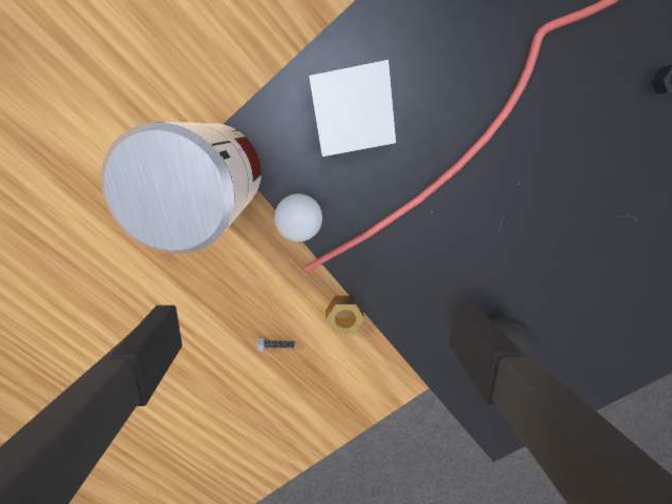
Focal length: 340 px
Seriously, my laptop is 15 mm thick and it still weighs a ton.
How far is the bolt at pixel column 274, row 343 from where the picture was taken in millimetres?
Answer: Looks like 338 mm.
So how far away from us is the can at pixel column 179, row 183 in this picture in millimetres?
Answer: I'd estimate 178 mm.
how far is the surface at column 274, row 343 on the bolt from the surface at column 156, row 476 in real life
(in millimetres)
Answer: They're about 255 mm apart.
